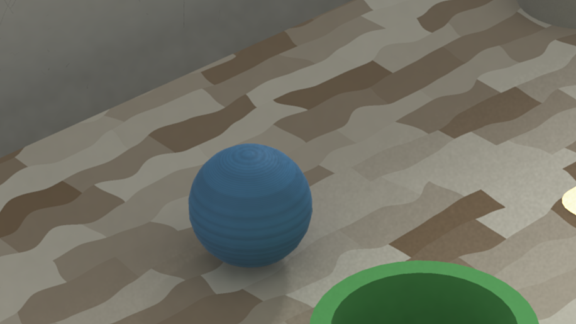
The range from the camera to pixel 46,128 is 113.4 centimetres.
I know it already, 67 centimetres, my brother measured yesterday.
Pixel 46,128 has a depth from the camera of 67 centimetres.
